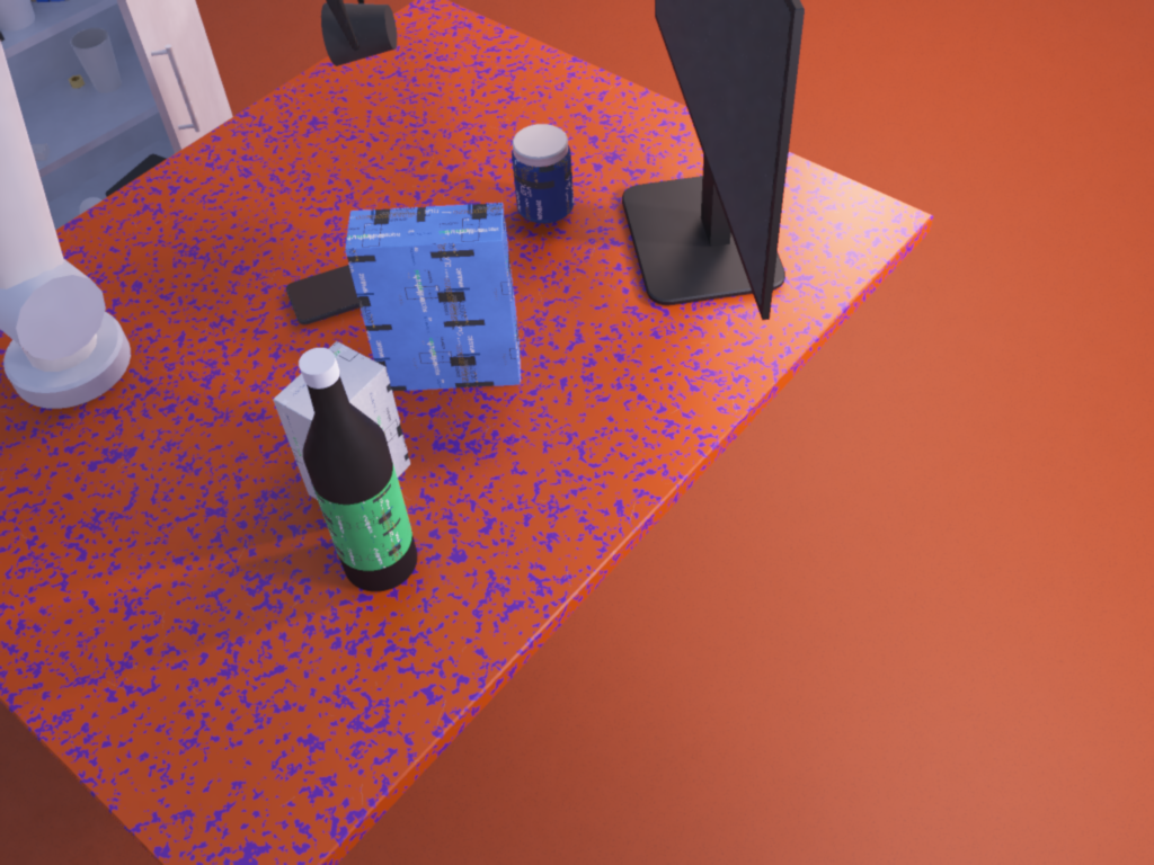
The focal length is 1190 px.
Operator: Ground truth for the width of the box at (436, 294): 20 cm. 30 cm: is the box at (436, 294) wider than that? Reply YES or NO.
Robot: NO
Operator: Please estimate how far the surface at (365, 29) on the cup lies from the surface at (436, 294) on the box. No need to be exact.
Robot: 53 cm
